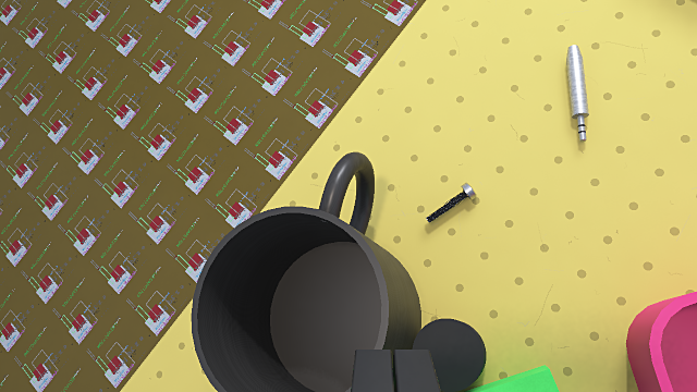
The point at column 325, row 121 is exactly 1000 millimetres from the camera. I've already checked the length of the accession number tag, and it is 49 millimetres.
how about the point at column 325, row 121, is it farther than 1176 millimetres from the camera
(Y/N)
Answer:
N
